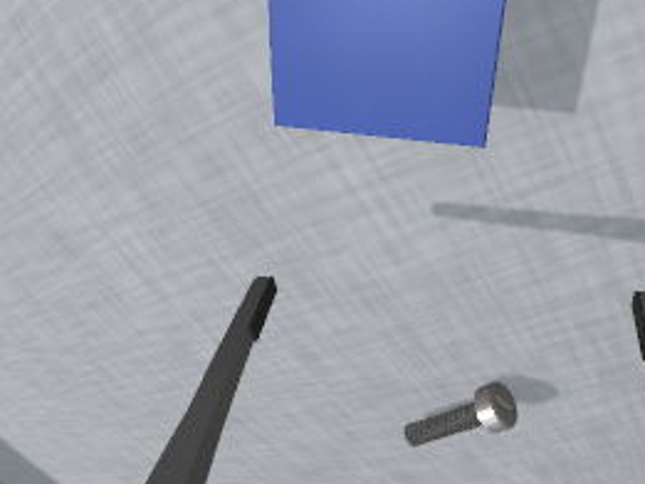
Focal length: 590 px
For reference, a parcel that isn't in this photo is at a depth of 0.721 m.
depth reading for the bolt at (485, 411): 0.2 m
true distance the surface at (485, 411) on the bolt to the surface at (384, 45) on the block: 0.14 m
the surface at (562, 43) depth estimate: 0.123 m
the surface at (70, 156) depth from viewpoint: 0.188 m
